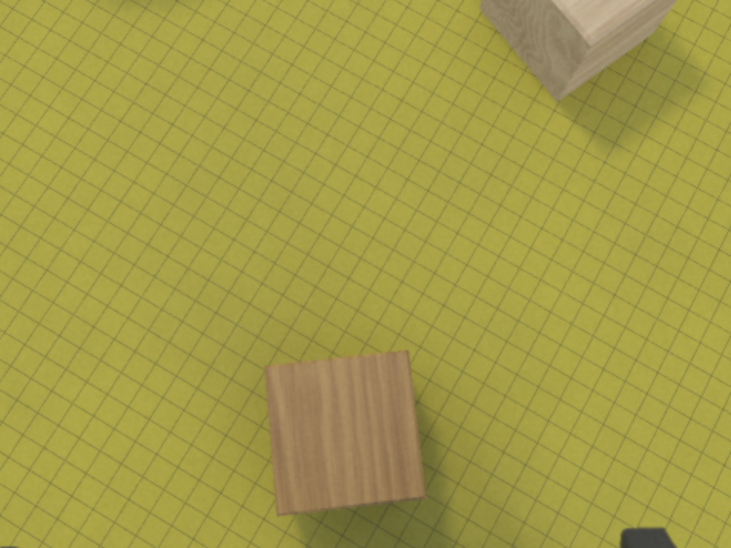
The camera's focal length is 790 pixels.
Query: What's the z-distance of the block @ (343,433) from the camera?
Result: 219 mm
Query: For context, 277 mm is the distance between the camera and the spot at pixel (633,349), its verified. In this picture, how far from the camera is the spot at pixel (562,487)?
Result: 268 mm
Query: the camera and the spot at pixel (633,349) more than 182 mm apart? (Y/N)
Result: Y
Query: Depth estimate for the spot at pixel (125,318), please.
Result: 279 mm
